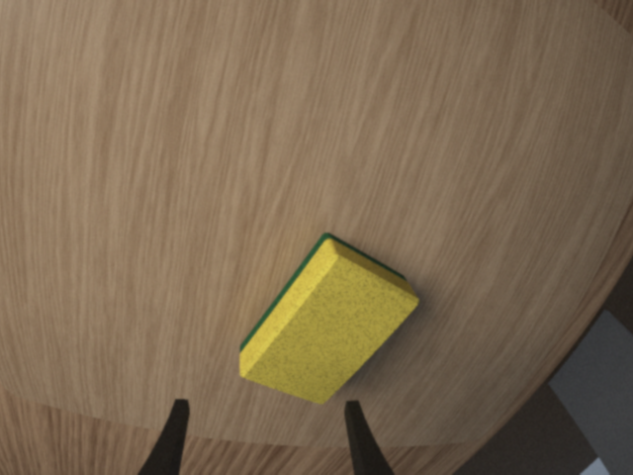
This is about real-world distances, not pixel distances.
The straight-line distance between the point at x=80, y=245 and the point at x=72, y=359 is 9 cm.
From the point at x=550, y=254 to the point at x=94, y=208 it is 27 cm.
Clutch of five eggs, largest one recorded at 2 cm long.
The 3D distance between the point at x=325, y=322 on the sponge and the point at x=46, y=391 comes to 21 cm.
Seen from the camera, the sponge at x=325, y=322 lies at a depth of 19 cm.
